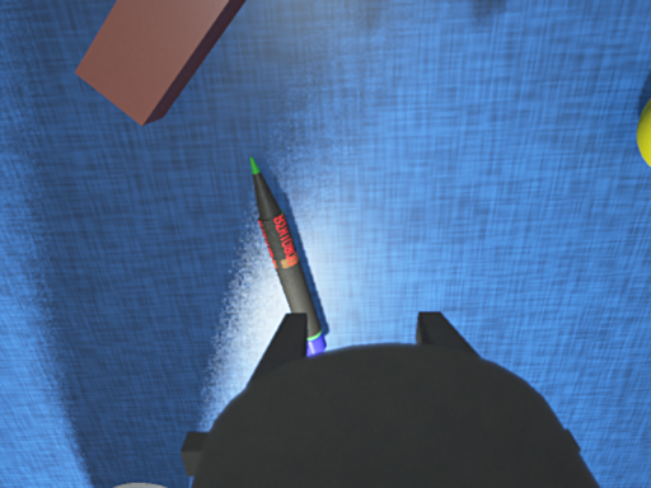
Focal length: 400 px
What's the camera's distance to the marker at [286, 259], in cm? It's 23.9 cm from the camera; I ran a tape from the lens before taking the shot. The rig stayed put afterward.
23.9 cm
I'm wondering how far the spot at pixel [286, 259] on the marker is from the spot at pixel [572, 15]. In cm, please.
19.7 cm
